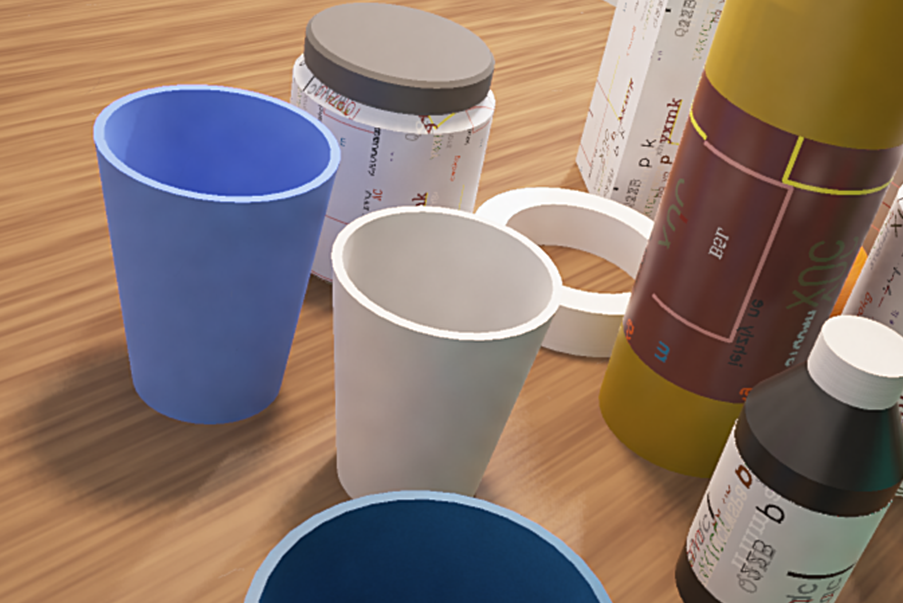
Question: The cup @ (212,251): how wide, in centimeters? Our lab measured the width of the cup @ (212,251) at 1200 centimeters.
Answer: It looks closer to 6.8 centimeters, so I'd double-check that 1200 centimeters.

